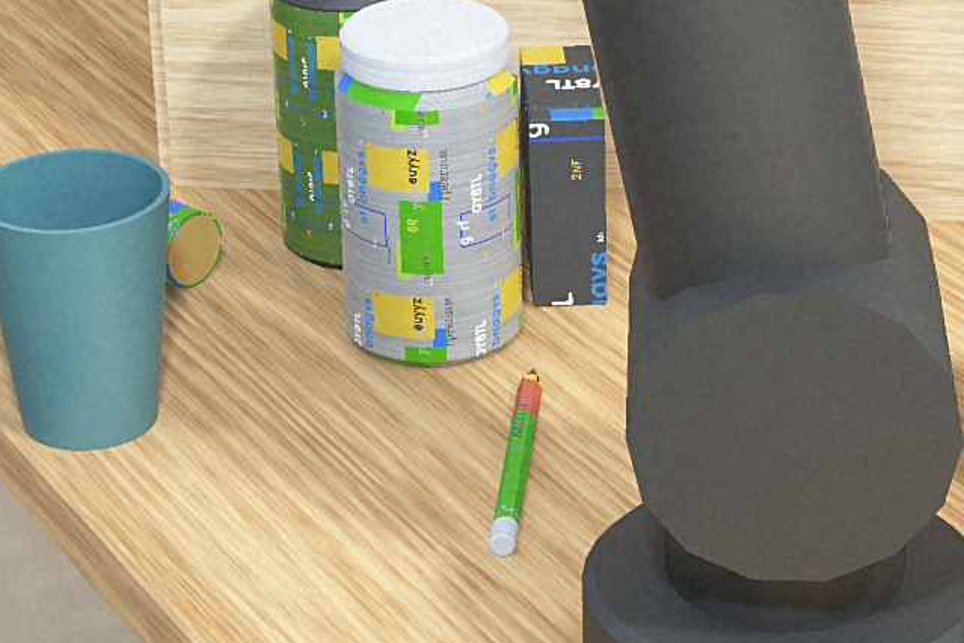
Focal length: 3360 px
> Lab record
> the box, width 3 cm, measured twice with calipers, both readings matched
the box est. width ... 3 cm.
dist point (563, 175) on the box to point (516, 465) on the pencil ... 14 cm.
